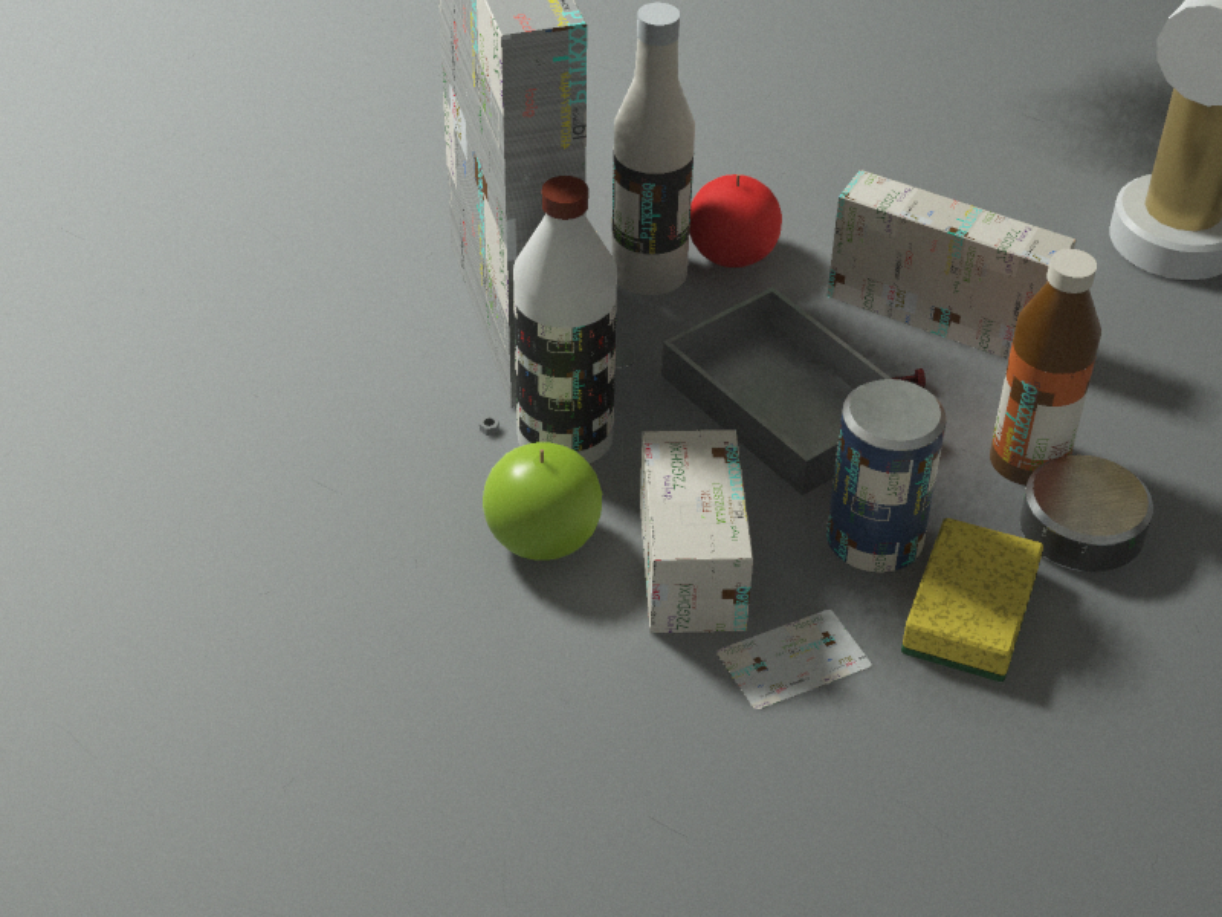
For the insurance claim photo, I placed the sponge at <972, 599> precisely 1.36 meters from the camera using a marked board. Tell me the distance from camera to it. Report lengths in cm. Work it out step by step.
Depth ≈ 136.0 cm (from the question)
No estimate is needed, so the answer is 136.0 cm.
